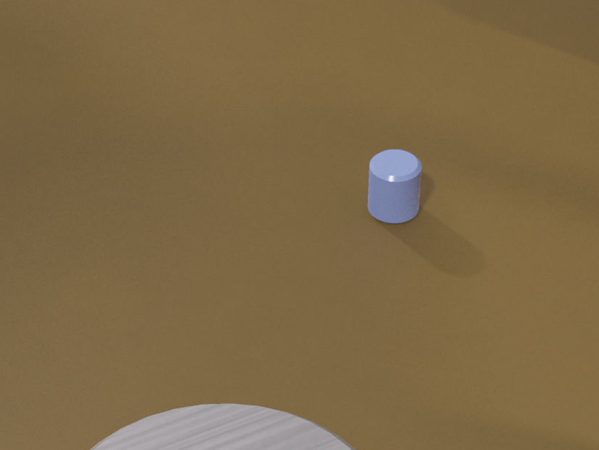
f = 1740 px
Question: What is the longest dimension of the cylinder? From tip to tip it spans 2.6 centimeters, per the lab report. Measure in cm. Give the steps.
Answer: Real size = 2.6 cm (as stated)
There's nothing to calculate: the length is 2.6 cm.
